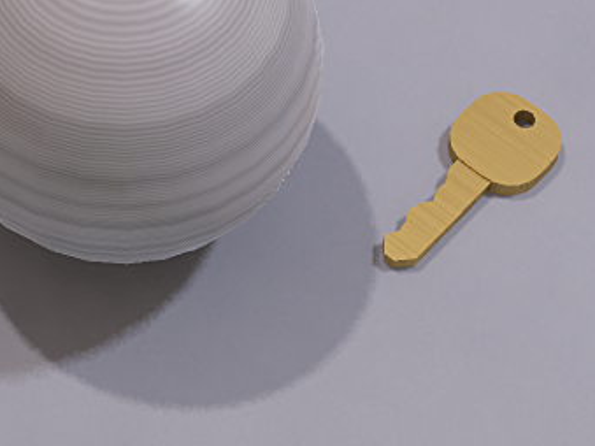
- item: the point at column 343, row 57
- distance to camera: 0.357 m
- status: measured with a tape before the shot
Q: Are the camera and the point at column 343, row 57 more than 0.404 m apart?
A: no
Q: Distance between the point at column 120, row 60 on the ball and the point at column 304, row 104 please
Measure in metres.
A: around 0.03 m
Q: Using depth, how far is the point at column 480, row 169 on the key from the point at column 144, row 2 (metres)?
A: around 0.072 m
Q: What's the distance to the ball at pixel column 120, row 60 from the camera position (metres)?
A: around 0.292 m
